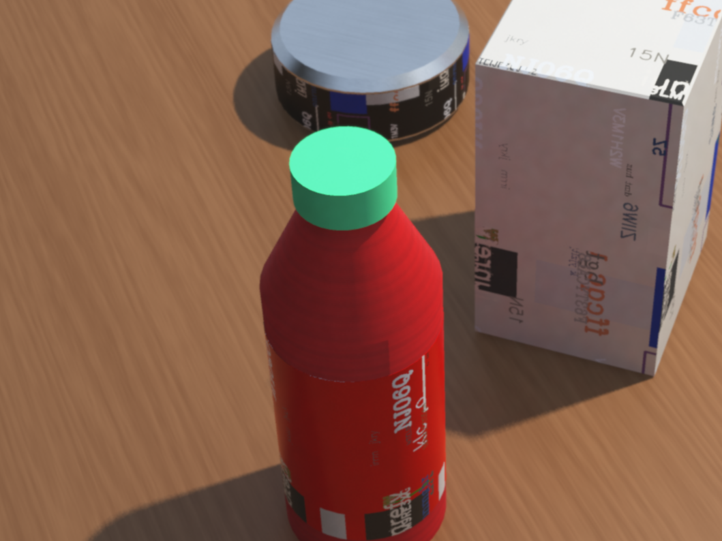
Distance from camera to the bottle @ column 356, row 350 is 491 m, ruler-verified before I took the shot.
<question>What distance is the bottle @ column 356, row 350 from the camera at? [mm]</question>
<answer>Roughly 491 millimeters. The 491 m figure must have the wrong number or unit.</answer>
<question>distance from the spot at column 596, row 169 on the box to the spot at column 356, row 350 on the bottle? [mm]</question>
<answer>121 millimeters</answer>
